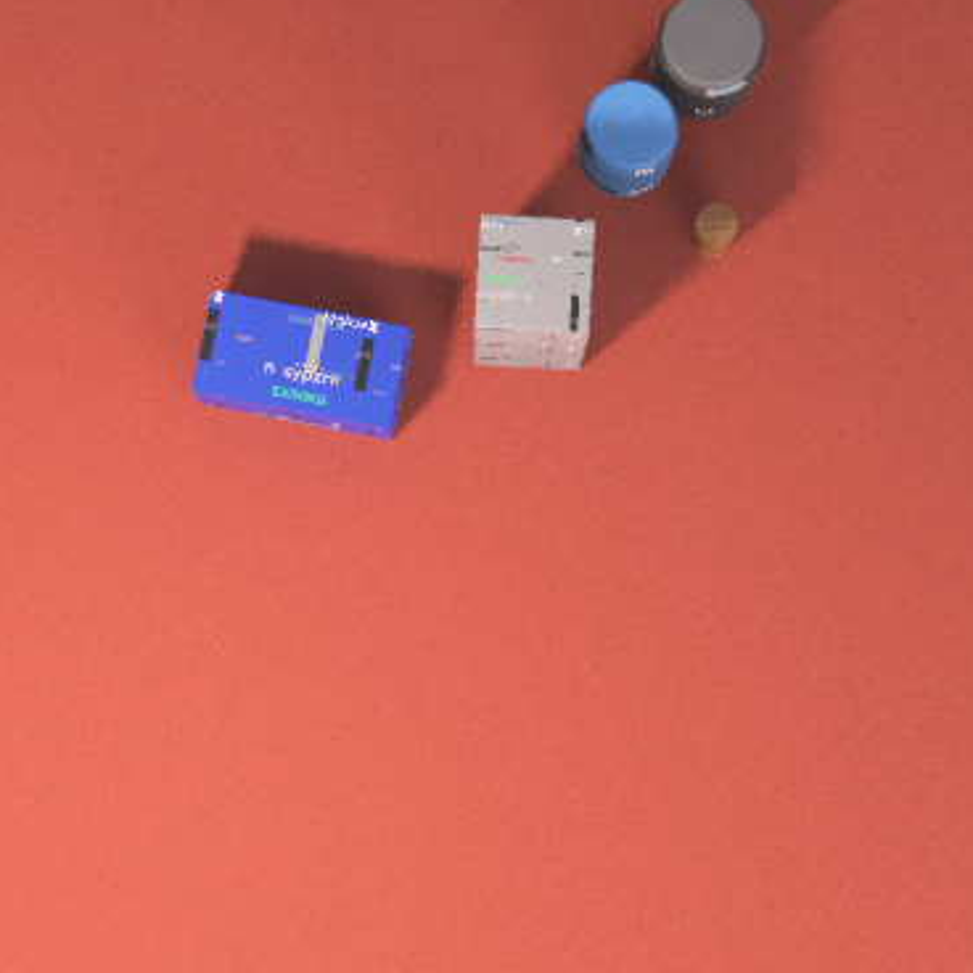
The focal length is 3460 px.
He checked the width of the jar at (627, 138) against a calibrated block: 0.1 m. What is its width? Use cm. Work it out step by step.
Physical size ≈ 10.0 cm (your figure)
Answer: 10.0 cm
